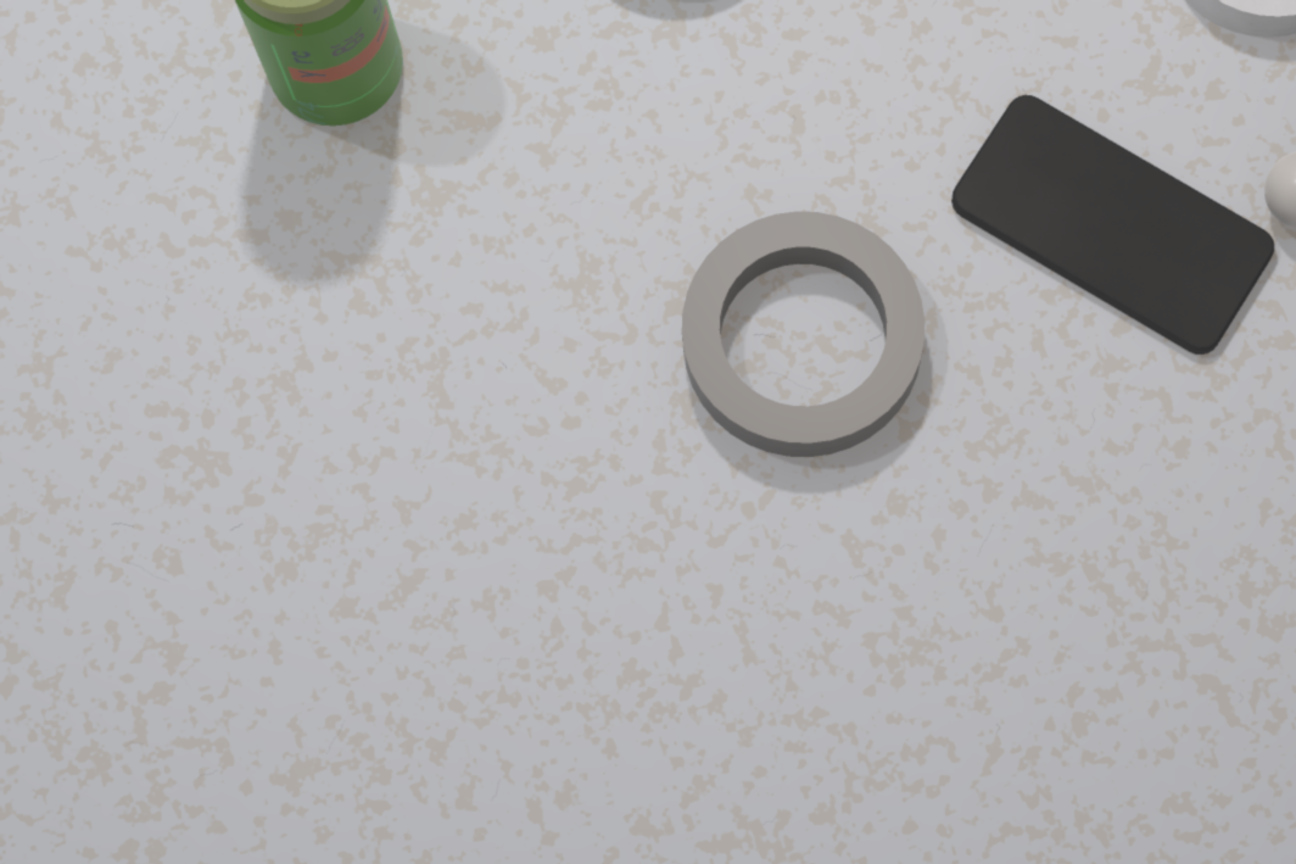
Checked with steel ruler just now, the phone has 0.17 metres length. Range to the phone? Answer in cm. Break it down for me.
Actual size = 17.0 cm, as given
Endpoints: (981, 145), (1244, 301)
Size in the image = sqrt((1244 - 981)**2 + (301 - 145)**2) = 306 px
Focal length ~ 2870 px
Distance from the camera = focal length * actual size / size in the image = 2870 * 17.0 / 306 = 159.4 cm
